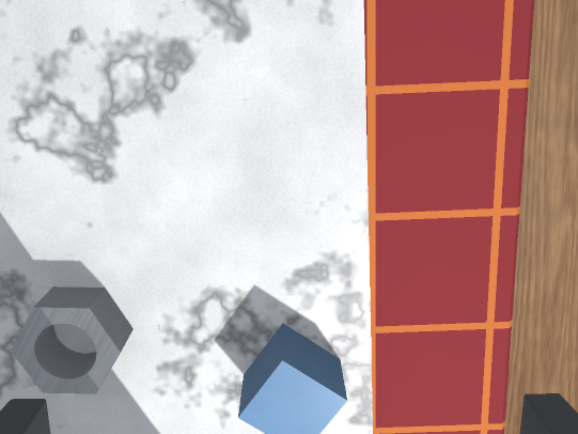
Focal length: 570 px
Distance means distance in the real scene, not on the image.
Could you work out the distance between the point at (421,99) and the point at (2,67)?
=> 162 millimetres.
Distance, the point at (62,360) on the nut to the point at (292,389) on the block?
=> 100 millimetres.
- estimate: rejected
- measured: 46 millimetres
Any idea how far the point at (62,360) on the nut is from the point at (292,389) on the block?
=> 46 millimetres.
